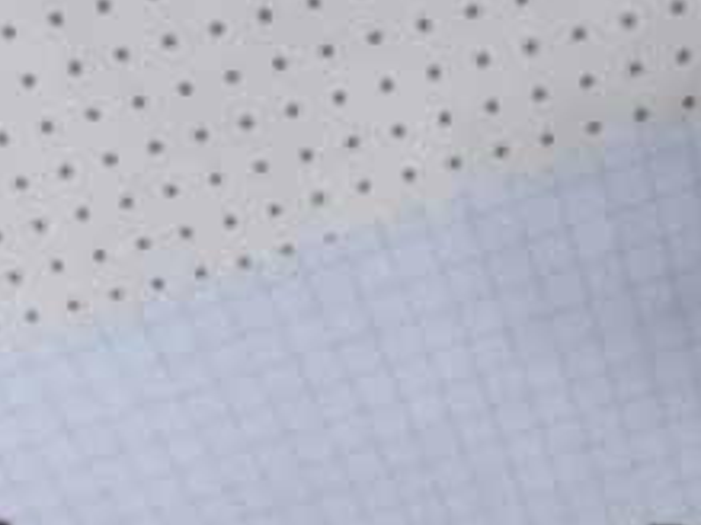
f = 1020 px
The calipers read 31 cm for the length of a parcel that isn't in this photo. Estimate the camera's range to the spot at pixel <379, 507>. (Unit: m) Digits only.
0.26
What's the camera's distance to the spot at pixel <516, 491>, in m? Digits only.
0.259
